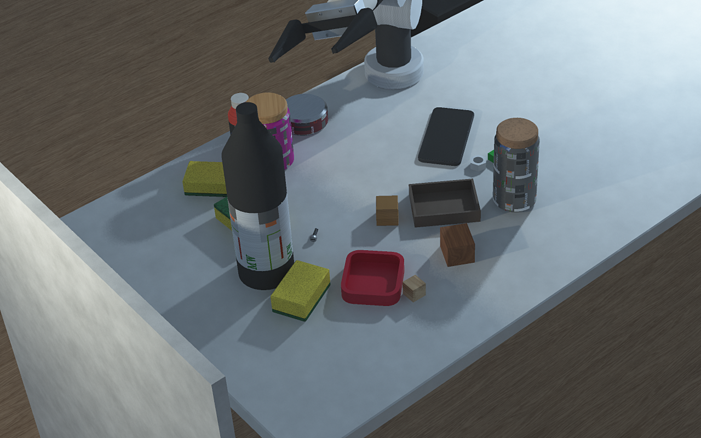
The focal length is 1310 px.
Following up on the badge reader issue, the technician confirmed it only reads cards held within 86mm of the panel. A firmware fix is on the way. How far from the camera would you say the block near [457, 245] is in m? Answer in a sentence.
Seen from the camera, the block near [457, 245] lies at a depth of 2.01 m.
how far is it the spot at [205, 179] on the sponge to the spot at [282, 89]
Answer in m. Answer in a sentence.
Between the spot at [205, 179] on the sponge and the spot at [282, 89], the distance is 1.66 m.
